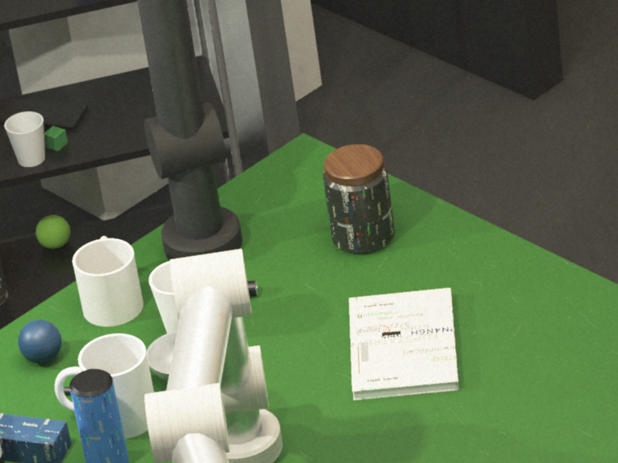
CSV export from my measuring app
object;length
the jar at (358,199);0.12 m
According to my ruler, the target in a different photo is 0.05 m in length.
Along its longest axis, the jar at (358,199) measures 0.12 m.
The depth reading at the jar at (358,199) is 3.23 m.
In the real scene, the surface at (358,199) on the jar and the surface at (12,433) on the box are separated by 0.47 m, point to point.
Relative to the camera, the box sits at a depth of 3.07 m.
